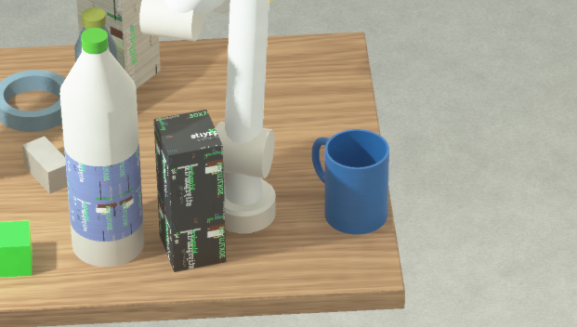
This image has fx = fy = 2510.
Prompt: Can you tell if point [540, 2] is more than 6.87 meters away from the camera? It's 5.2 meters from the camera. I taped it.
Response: nope

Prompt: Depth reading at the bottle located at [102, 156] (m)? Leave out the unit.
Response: 3.07

